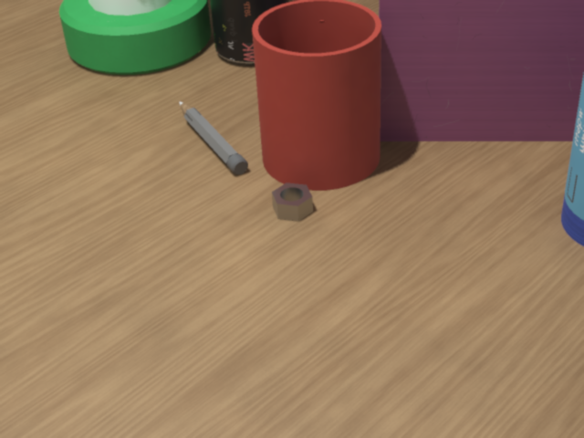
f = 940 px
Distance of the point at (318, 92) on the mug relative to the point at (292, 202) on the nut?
58 mm.
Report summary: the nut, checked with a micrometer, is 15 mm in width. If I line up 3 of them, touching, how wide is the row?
45 mm.
